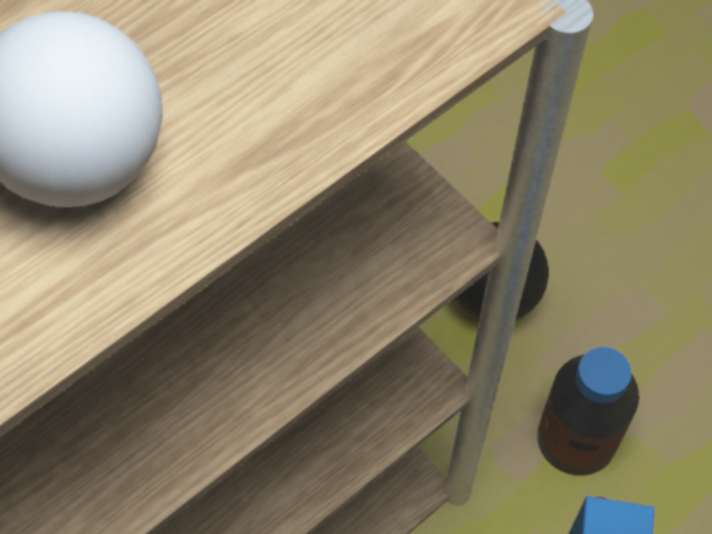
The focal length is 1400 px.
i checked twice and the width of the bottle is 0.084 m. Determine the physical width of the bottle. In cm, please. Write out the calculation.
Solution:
Physical size = 8.4 cm (from the question)
Answer: 8.4 cm
